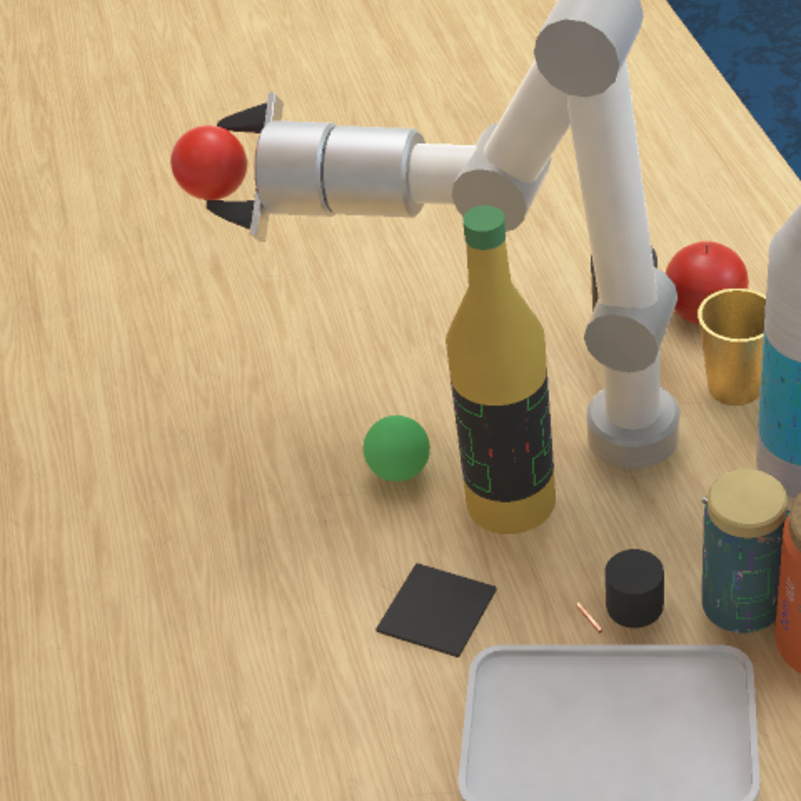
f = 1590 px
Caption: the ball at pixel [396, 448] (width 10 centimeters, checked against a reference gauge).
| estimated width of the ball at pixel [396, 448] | 10 centimeters. |
